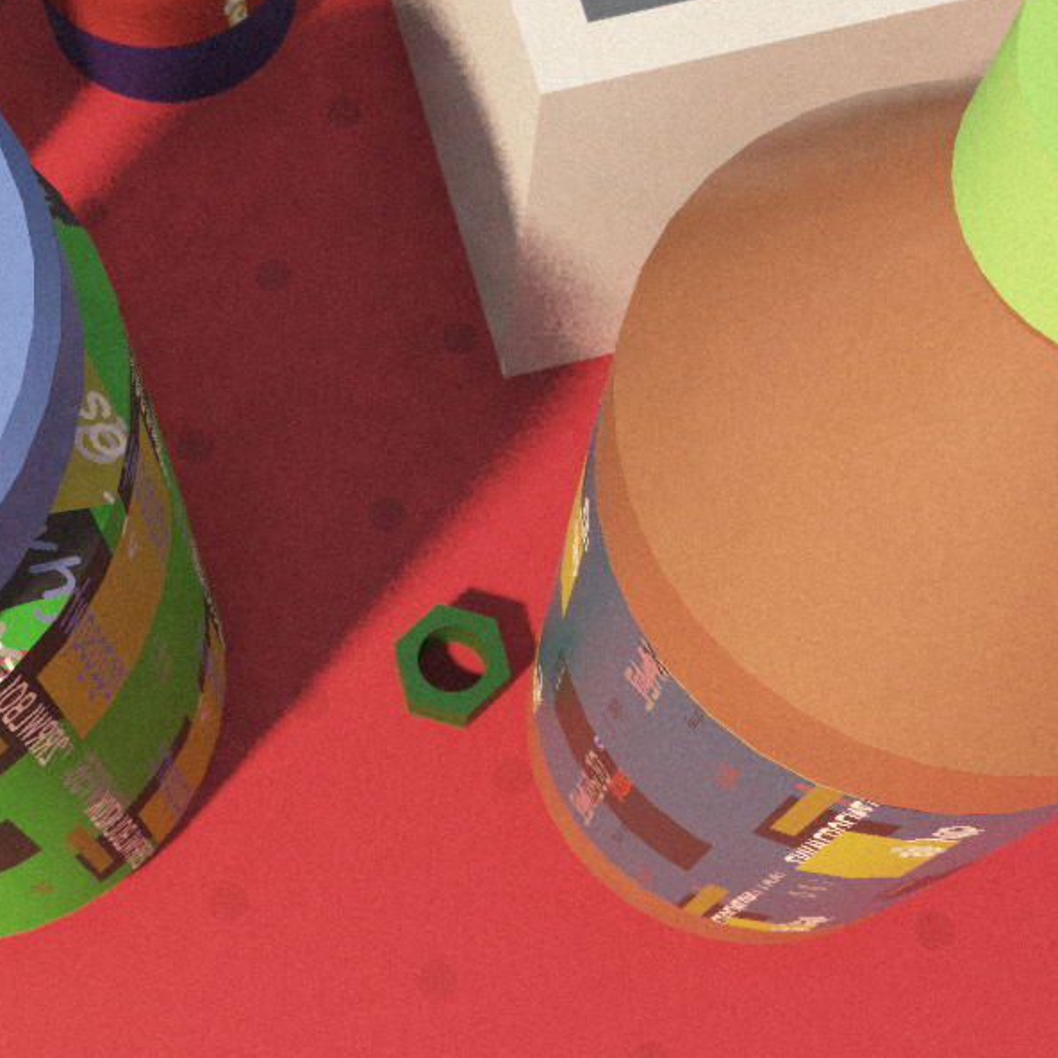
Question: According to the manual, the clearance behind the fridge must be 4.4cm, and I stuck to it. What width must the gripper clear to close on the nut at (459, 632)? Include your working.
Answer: Depth ~ 25.2 cm
Edge pixels: (399, 679), (503, 653)
Span in pixels = sqrt((503 - 399)**2 + (679 - 653)**2) = 107 px
Focal length ~ 1650 px
Actual span = depth * span in pixels / focal length = 25.2 * 107 / 1650 = 1.6 cm
